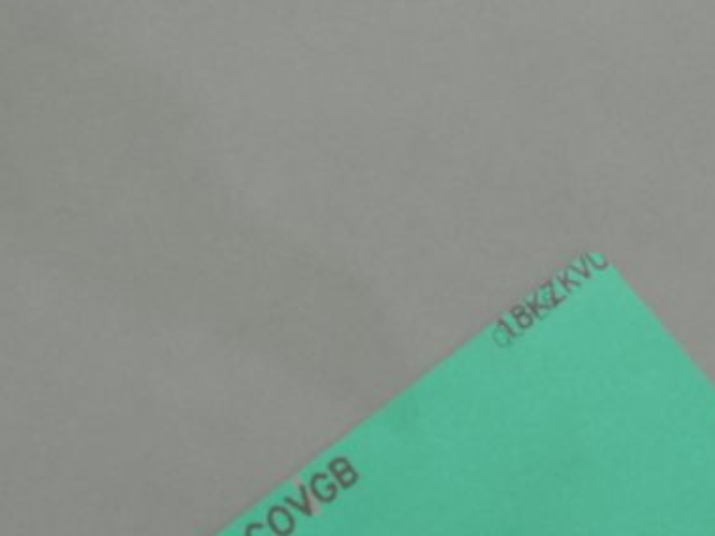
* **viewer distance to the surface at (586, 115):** 169 mm
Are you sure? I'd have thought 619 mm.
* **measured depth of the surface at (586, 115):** 169 mm
